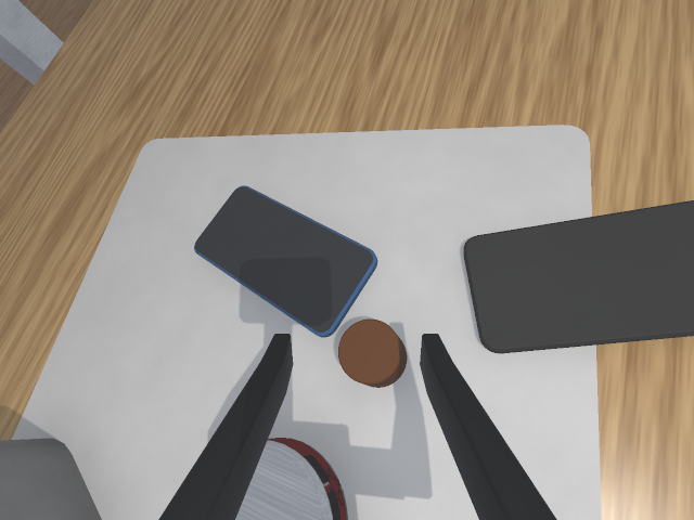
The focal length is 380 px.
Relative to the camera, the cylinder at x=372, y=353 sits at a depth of 8 inches.
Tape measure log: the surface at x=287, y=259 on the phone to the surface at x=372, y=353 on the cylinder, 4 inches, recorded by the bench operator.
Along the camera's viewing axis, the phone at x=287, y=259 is 11 inches out.
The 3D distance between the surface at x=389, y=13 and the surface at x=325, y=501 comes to 16 inches.
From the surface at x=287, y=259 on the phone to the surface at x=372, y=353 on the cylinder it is 4 inches.
